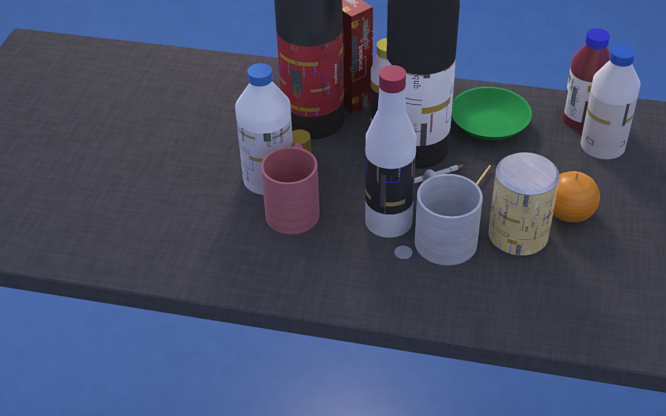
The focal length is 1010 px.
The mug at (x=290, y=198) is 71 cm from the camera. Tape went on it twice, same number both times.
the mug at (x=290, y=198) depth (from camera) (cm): 71
